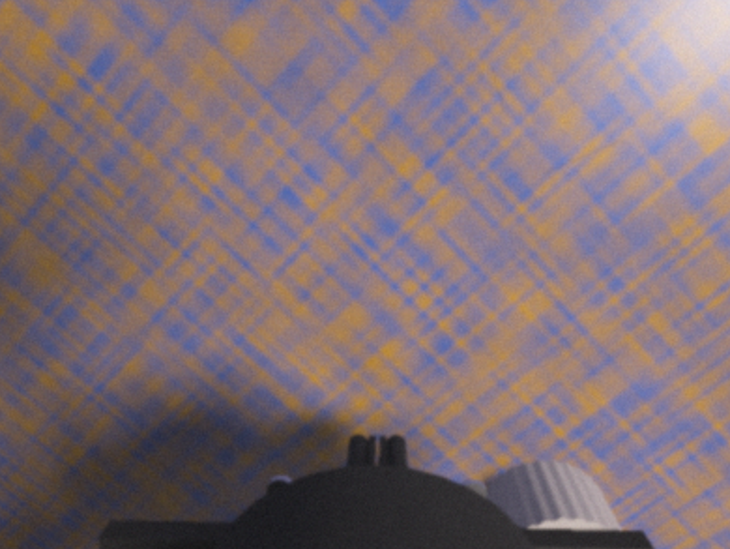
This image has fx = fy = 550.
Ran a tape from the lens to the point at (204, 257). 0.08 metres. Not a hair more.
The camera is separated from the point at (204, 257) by 0.08 metres.
